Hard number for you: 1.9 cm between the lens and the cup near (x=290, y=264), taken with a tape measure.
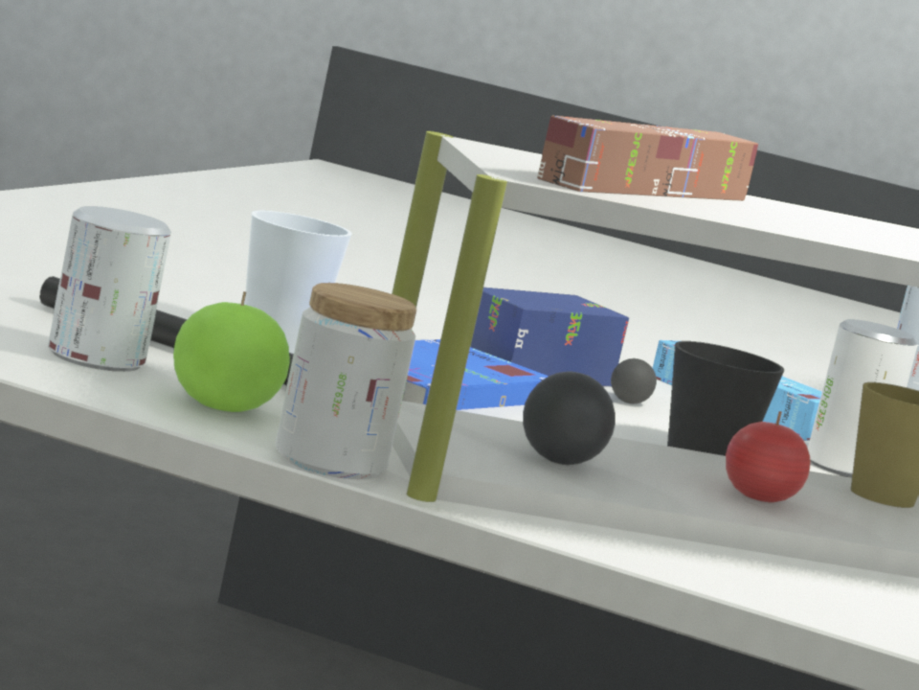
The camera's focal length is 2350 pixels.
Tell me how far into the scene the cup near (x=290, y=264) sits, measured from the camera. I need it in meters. About 1.89 m, going by the photo. Is 1.9 cm a typo?
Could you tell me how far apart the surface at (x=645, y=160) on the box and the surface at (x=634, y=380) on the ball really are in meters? Roughly 0.43 m
